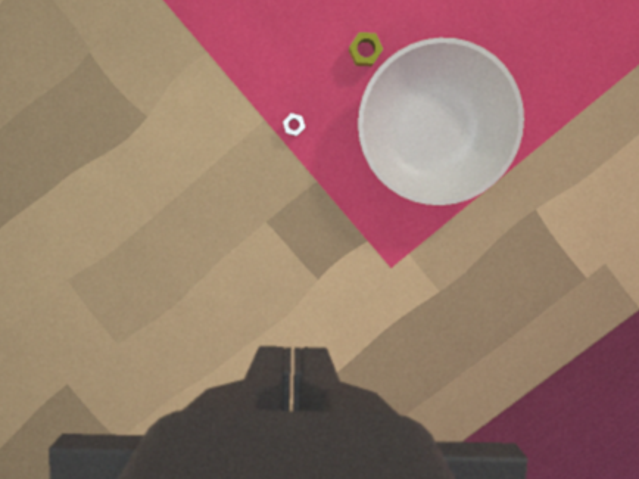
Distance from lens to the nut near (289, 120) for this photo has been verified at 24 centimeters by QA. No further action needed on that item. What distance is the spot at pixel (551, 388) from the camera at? around 45 centimeters
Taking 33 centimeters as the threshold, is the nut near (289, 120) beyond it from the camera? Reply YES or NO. NO
